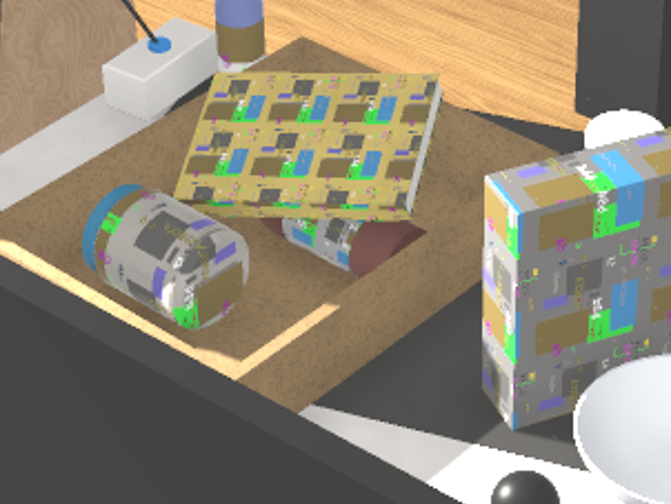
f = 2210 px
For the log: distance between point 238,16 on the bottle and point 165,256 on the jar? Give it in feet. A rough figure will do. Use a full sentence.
The 3D distance between point 238,16 on the bottle and point 165,256 on the jar comes to 1 ft.
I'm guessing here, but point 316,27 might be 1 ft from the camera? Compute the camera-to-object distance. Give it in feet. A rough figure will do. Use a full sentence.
The depth at point 316,27 is 12 ft.
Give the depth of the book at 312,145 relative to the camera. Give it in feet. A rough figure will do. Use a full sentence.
Seen from the camera, the book at 312,145 lies at a depth of 6 ft.
